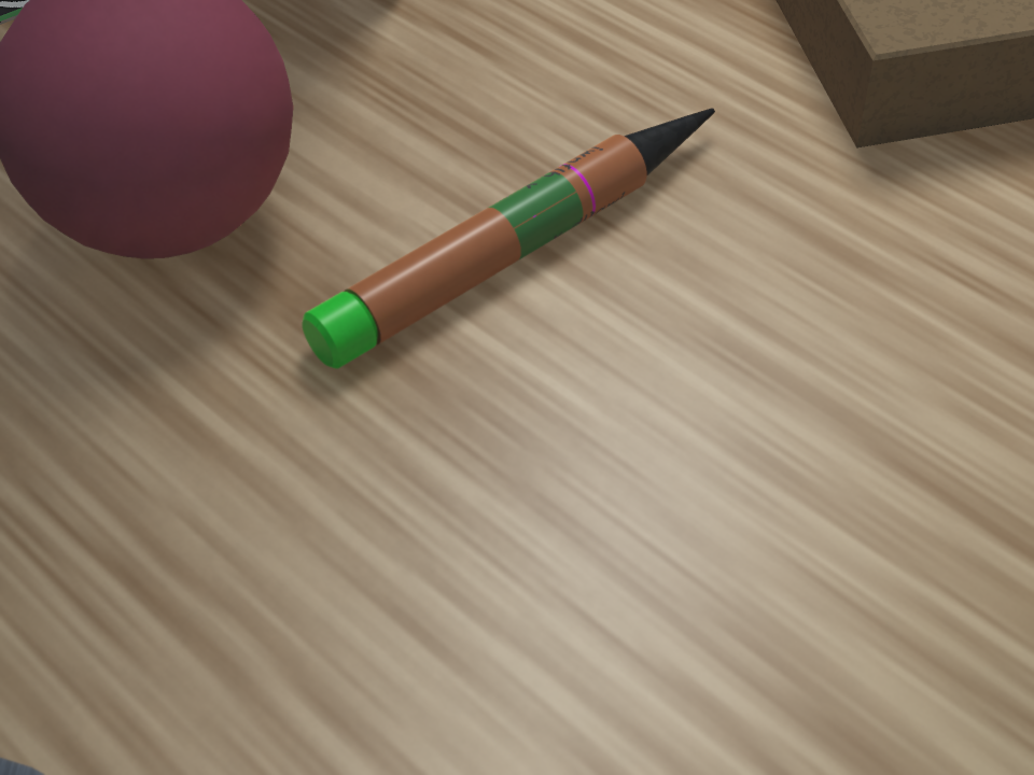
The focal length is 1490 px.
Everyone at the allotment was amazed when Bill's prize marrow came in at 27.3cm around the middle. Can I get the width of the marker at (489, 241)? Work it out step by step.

Distance from the camera: about 29.2 cm
Edge pixels: (497, 202), (527, 253)
Apparent size = sqrt((527 - 497)^2 + (253 - 202)^2) = 59 px
True size = distance from the camera * apparent size / focal length = 29.2 * 59 / 1490 = 1.2 cm
